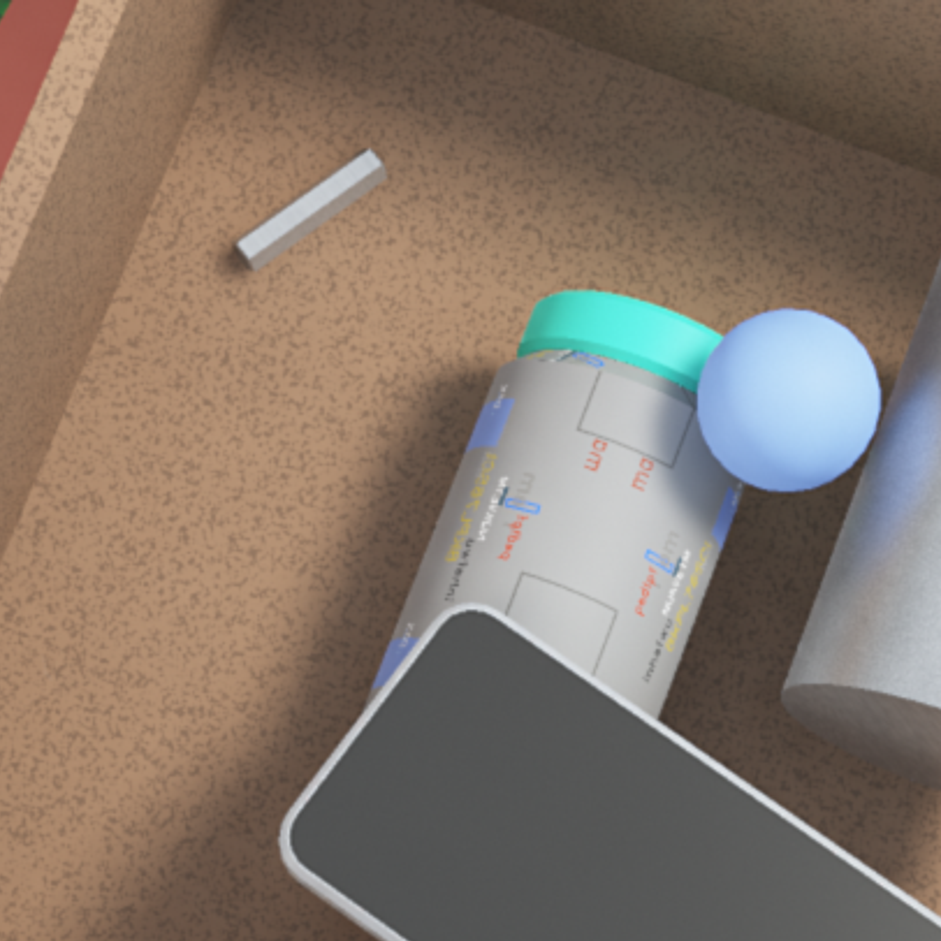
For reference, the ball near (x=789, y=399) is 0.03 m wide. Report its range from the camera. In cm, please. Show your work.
Real span = 3.0 cm (from the question)
Opposite edges: (698, 400), (877, 400)
Span in the image = 877 - 698 = 179 px
Focal length: about 2930 px
Depth = focal length * real span / span in the image = 2930 * 3.0 / 179 = 49.1 cm
